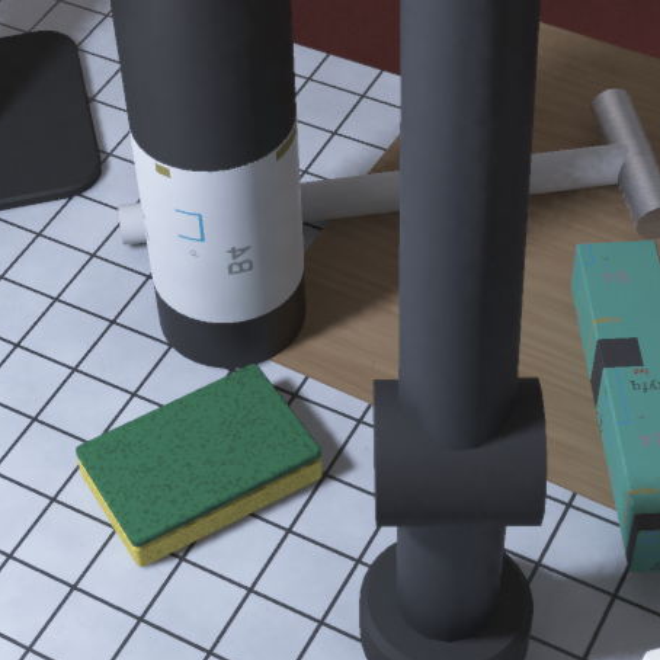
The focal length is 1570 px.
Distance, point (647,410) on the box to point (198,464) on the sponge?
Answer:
0.238 m
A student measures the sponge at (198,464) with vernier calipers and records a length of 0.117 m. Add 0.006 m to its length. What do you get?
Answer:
0.123 m
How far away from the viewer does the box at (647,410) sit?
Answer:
0.825 m
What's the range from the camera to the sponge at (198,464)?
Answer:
0.84 m
